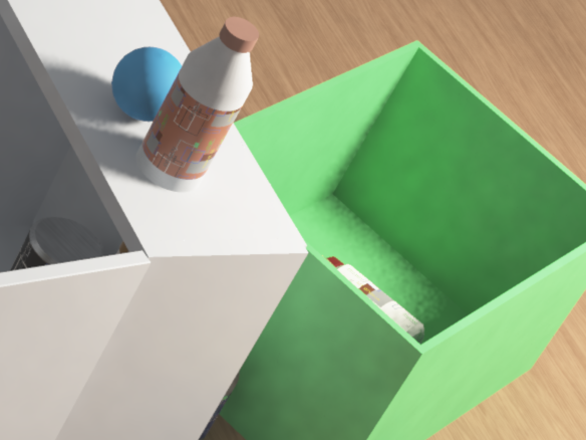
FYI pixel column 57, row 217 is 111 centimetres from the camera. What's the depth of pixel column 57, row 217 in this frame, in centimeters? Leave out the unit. 111
